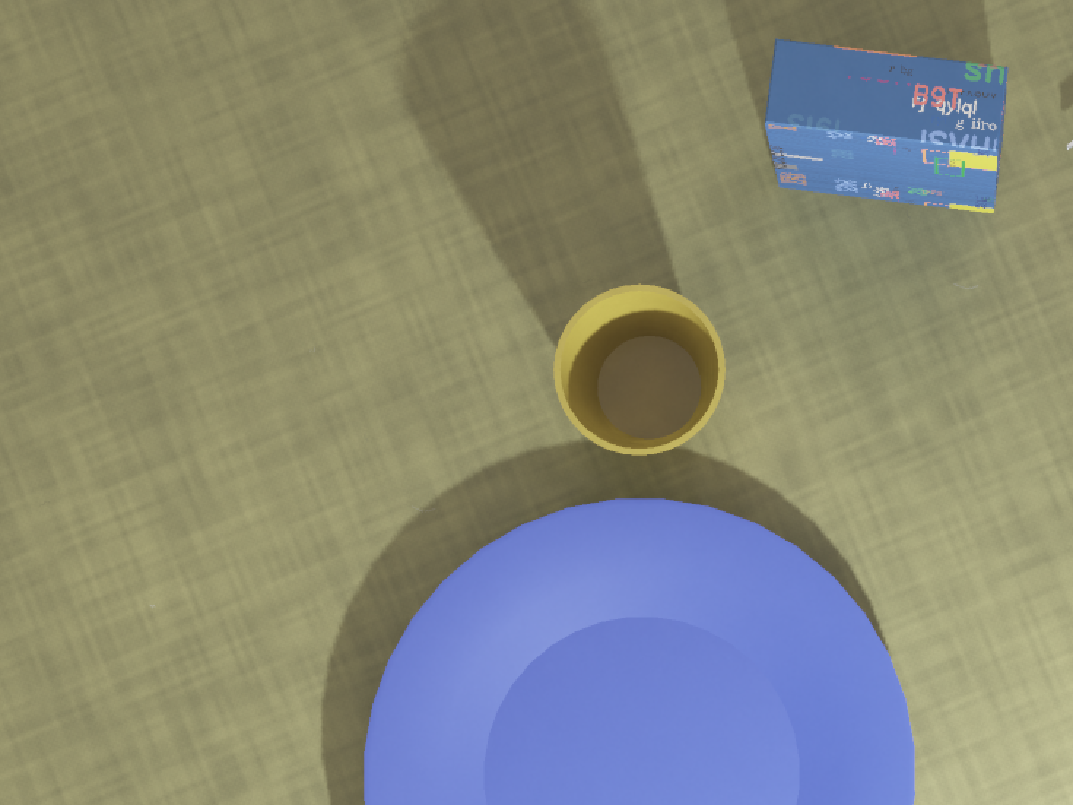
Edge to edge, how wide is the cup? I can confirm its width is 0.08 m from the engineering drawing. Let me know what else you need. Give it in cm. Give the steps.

Actual span ≈ 8.0 cm (from the question)
So the width is 8.0 cm.
